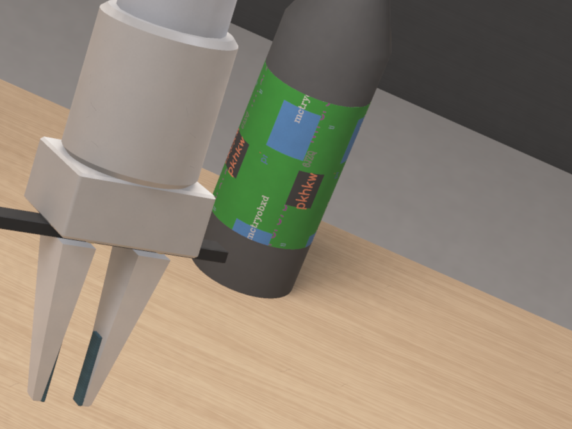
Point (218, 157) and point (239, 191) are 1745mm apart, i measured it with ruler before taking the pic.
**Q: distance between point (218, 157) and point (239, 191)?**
1745mm

